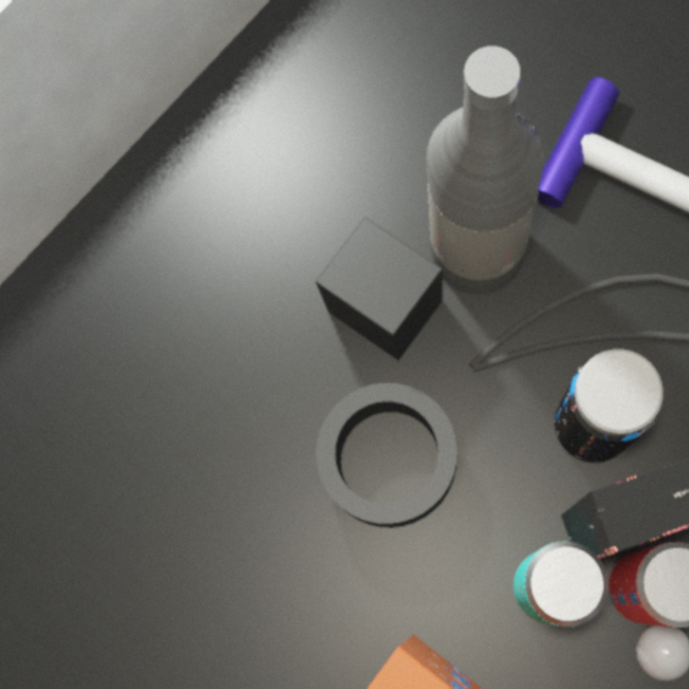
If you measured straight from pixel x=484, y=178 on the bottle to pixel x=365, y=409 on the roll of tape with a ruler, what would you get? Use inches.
8.9 inches

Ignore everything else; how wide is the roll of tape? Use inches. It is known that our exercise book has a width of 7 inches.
4 inches

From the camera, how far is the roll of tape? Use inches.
31.8 inches

